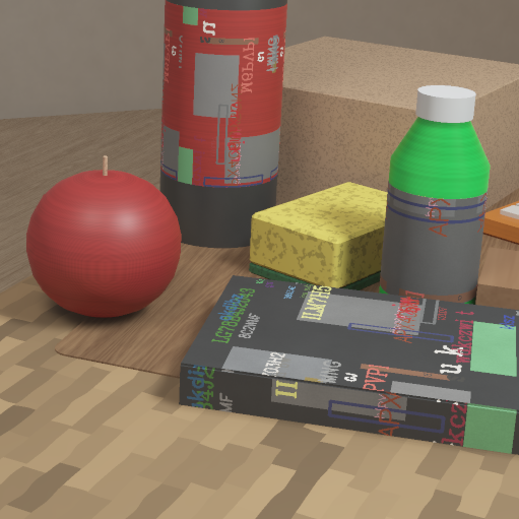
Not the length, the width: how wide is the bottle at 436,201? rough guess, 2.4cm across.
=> 5.1cm
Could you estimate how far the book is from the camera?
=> 57.9cm
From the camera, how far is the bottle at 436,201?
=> 64.8cm
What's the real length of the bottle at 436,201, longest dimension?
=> 11.2cm
